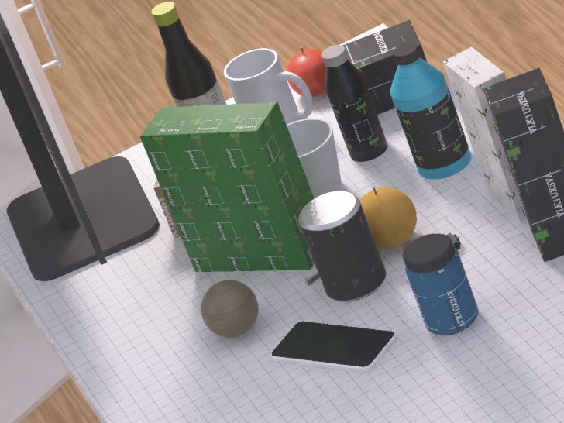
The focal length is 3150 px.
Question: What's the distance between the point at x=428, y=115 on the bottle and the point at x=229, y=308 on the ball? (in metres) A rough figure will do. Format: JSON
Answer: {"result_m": 0.4}

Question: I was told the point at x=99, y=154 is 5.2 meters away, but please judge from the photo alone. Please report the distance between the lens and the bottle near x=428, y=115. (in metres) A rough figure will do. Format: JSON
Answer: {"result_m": 3.7}

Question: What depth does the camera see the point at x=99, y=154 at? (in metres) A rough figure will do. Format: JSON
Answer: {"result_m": 5.4}

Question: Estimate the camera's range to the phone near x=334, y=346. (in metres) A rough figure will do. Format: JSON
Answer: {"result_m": 3.6}

